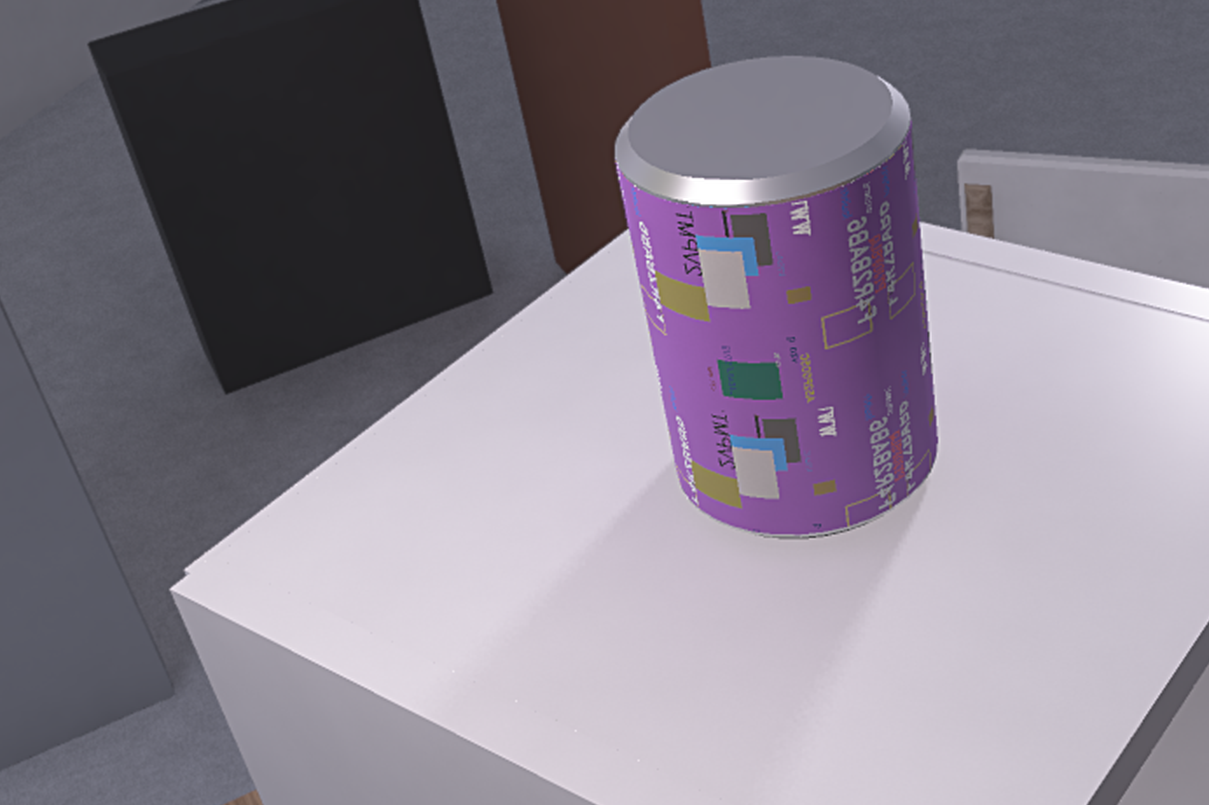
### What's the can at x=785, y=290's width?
71 mm

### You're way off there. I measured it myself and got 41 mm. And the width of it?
41 mm

